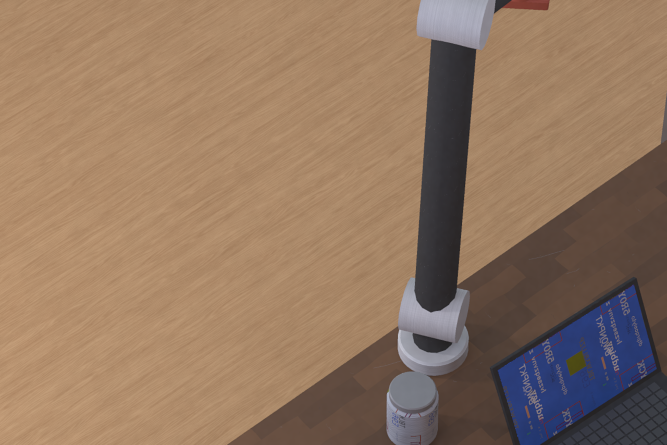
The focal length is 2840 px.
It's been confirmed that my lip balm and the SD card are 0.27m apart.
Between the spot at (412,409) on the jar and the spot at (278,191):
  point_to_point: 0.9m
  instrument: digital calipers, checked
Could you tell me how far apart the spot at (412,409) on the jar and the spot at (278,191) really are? 0.9m.
